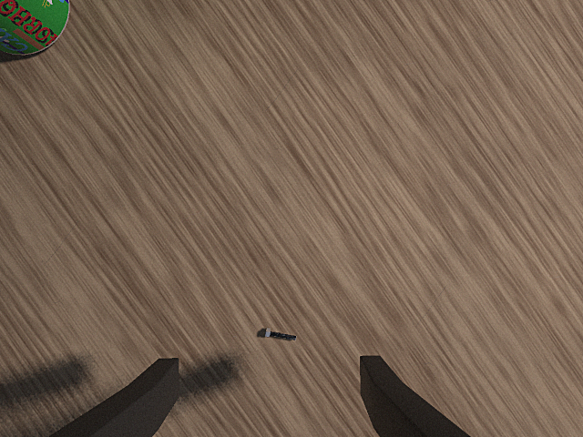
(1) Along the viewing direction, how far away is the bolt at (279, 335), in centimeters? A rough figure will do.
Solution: roughly 19 cm
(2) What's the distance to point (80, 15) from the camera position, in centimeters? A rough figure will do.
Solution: roughly 19 cm
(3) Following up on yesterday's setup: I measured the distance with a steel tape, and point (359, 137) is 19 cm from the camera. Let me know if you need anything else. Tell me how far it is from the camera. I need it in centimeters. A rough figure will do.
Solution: 19 cm
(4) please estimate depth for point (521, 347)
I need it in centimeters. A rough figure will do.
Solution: roughly 19 cm
